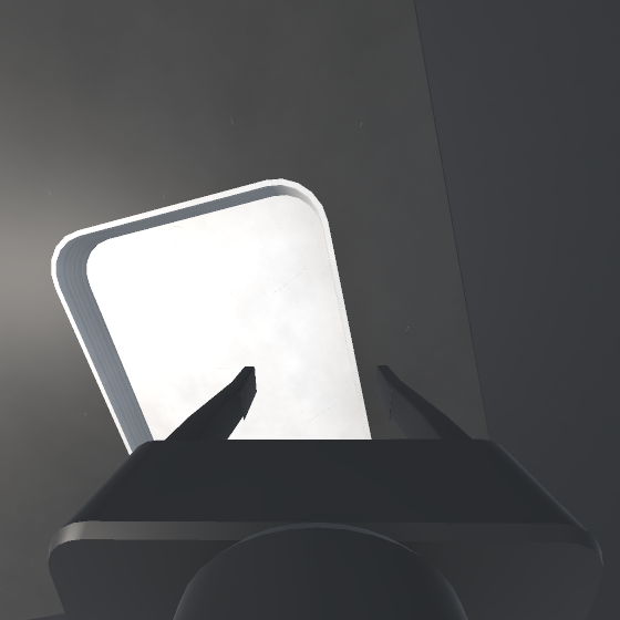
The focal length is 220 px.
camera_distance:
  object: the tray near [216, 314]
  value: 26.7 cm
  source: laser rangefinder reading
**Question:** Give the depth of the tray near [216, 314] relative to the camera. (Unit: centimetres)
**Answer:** The range from the camera to the tray near [216, 314] is 26.7 cm.

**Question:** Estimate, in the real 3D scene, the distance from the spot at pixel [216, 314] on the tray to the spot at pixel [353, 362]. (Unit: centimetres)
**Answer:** From the spot at pixel [216, 314] on the tray to the spot at pixel [353, 362] it is 16.9 cm.

